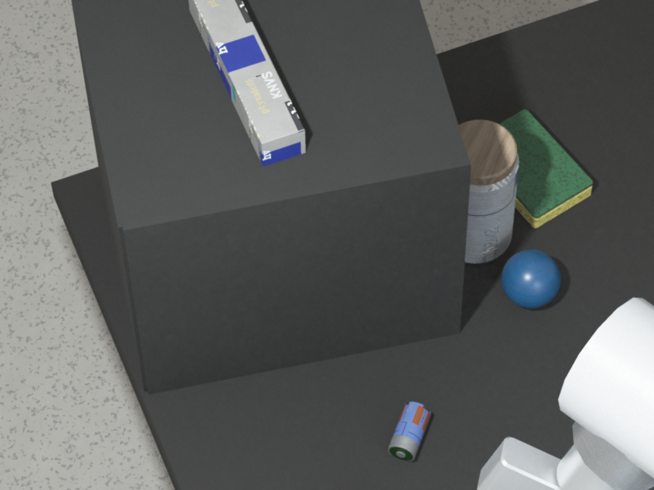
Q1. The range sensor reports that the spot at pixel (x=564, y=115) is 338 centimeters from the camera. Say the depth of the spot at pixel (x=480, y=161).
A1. Depth: 308 centimeters.

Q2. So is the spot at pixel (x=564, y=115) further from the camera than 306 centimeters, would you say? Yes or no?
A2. yes

